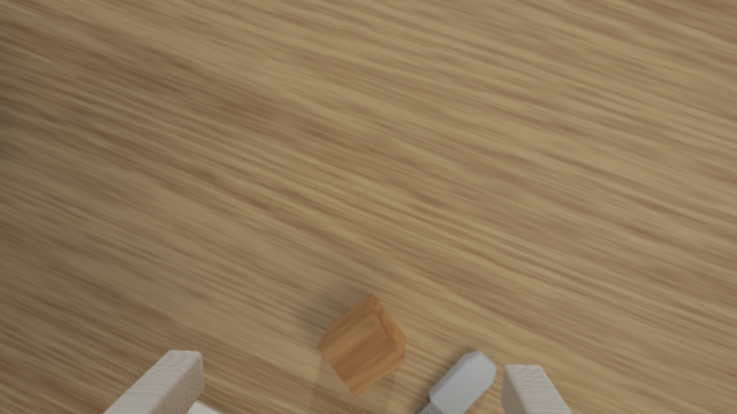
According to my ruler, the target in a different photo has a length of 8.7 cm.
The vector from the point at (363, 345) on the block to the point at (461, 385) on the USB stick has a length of 5 cm.
